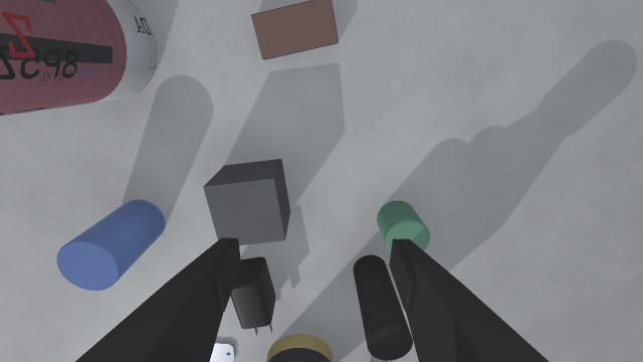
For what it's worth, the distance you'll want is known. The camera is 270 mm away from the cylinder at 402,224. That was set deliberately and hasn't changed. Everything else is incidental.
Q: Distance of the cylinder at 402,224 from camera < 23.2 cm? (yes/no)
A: No
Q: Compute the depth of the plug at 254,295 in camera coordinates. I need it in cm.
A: 29.4
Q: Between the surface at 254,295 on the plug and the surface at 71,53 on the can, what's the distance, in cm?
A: 23.7
